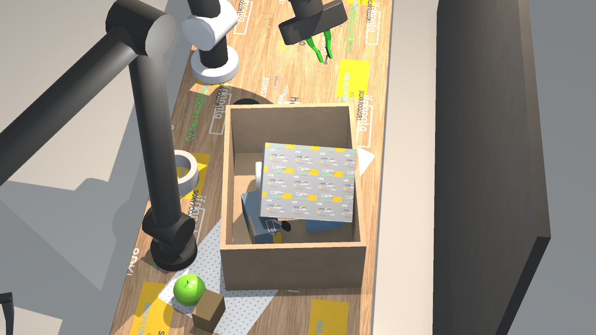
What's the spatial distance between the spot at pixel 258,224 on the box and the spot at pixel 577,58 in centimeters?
191 cm.
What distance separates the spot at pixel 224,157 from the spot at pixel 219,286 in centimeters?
29 cm.
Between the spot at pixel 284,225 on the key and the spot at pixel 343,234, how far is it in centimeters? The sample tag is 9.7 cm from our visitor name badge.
15 cm.
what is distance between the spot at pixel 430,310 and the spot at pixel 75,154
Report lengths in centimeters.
136 cm.
